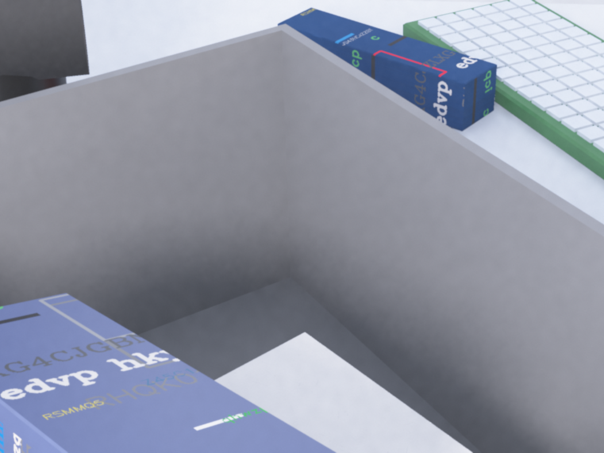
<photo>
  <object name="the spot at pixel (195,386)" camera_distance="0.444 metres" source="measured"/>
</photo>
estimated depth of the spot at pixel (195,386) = 0.444 metres
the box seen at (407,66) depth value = 1.007 metres
